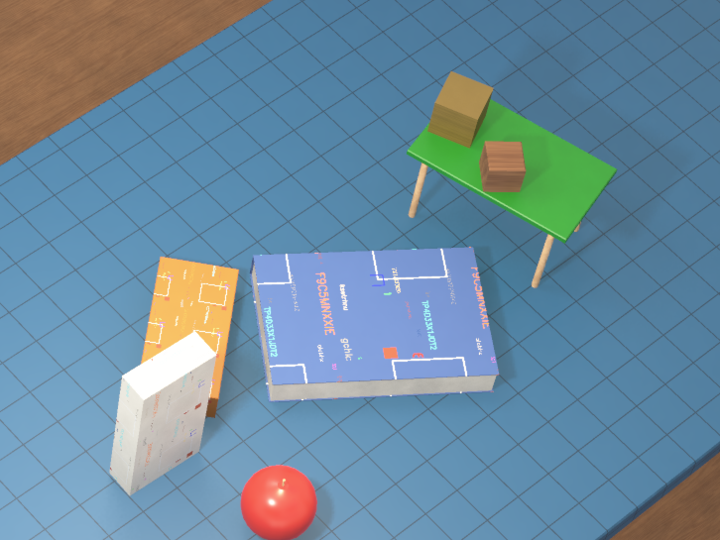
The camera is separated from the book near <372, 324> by 2.96 m.
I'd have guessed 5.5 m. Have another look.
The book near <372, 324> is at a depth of 2.96 m.
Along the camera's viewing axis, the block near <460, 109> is 2.98 m out.
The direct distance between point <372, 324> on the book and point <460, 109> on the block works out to 0.25 m.
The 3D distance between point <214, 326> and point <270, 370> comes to 0.08 m.
